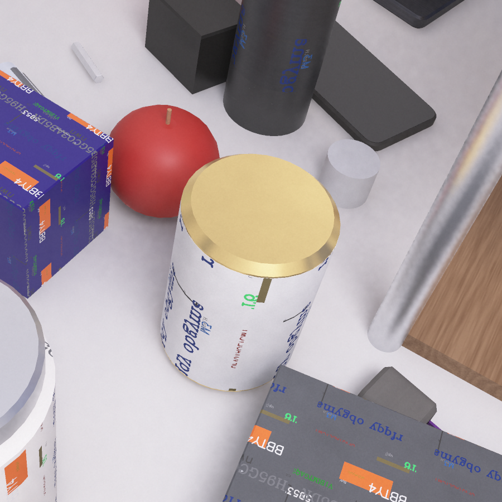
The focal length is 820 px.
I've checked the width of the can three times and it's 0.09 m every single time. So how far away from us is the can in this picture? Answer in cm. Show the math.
Physical size = 9.0 cm (from the question)
Opposite edges: (171, 260), (319, 285)
Size in pixels = √((319 − 171)² + (285 − 260)²) = 150 px
Depth = focal length × physical size / size in pixels = 820 × 9.0 / 150 = 49.2 cm
